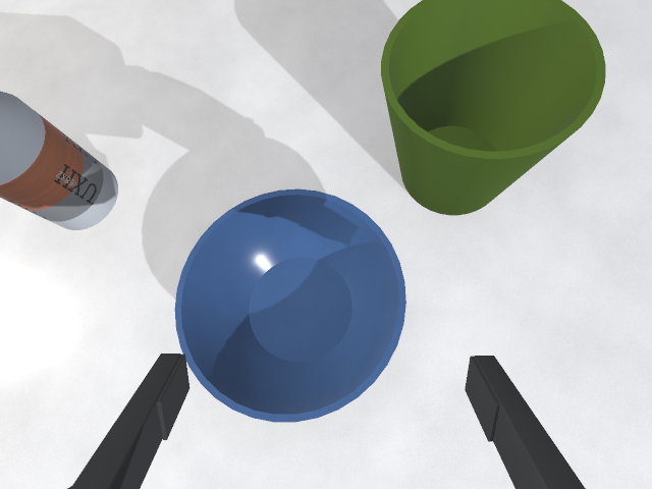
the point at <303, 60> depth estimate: 11 inches
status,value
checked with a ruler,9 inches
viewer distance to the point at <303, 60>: 9 inches
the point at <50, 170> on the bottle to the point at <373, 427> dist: 7 inches
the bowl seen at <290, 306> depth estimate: 7 inches
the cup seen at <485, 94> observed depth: 7 inches
